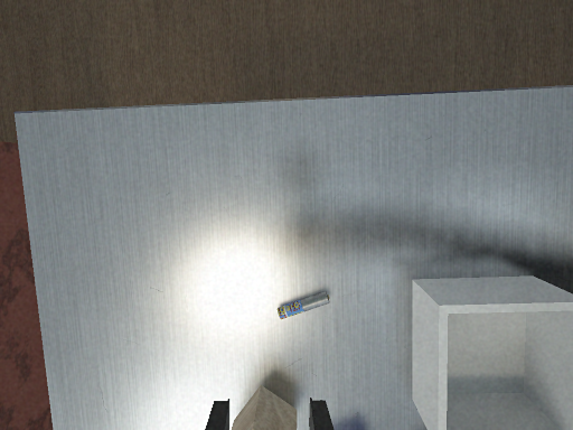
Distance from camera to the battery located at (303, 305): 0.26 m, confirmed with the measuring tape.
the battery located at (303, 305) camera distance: 0.26 m.
